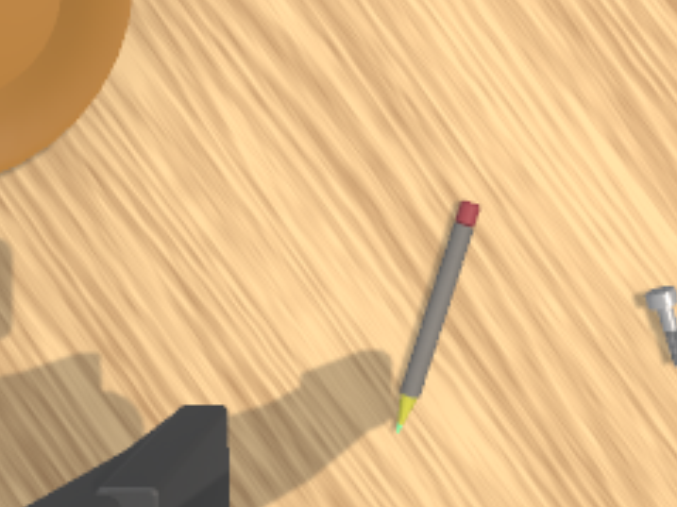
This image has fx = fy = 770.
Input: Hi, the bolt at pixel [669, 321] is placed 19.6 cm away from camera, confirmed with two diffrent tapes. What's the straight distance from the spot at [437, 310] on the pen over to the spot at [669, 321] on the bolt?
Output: Straight line: 6.1 cm.
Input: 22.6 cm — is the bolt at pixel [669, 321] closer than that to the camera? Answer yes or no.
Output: Yes
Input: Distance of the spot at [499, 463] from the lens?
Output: Depth: 21.2 cm.
